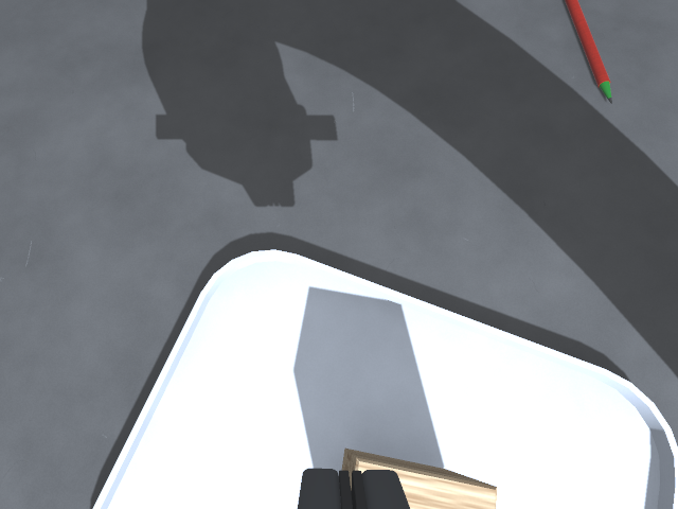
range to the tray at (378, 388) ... 9.3 in
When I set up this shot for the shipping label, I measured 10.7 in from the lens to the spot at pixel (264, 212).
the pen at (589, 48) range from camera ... 12.7 in
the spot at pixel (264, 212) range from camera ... 10.7 in
